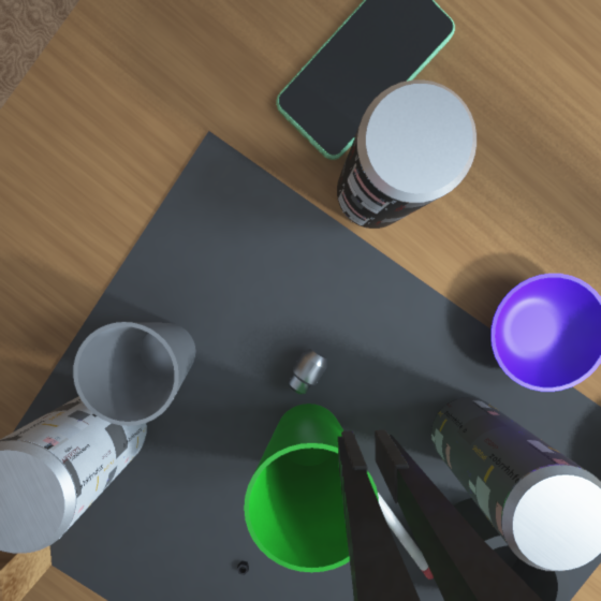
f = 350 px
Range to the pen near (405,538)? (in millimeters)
324mm
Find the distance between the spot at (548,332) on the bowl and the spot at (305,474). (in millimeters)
252mm
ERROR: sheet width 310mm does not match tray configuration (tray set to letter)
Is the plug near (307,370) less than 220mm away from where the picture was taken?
no
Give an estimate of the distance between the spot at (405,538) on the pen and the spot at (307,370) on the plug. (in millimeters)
185mm
